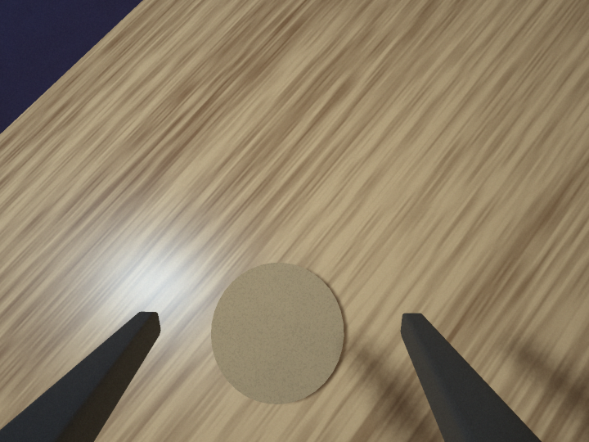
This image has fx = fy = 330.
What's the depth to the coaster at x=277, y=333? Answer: approx. 23.5 cm
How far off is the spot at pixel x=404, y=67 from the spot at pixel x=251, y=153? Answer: approx. 15.3 cm
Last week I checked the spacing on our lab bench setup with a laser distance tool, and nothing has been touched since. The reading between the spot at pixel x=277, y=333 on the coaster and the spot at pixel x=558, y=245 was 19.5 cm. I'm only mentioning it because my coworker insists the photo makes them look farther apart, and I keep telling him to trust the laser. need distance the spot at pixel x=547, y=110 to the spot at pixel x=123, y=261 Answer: approx. 33.8 cm
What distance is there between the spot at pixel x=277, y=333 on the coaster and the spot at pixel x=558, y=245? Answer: 19.5 cm
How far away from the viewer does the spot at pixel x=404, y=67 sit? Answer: approx. 27.2 cm
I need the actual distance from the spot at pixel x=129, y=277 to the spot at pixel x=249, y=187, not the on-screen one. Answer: approx. 11.2 cm
